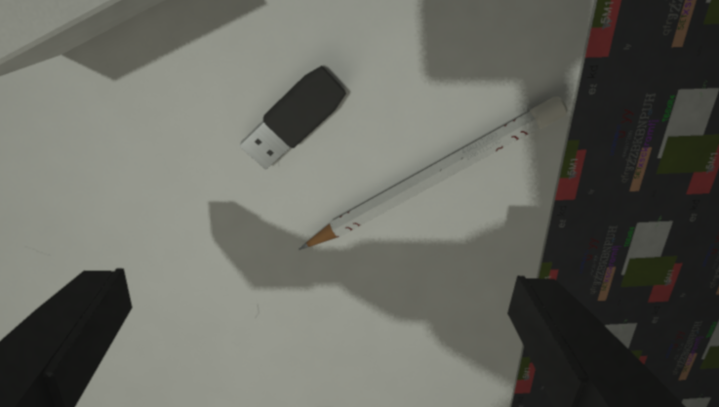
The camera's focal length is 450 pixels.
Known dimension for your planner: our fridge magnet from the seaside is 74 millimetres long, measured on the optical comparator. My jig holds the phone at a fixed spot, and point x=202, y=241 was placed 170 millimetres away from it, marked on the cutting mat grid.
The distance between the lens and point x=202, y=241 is 170 millimetres.
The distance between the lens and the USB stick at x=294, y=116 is 143 millimetres.
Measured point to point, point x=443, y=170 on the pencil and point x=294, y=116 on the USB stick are 54 millimetres apart.
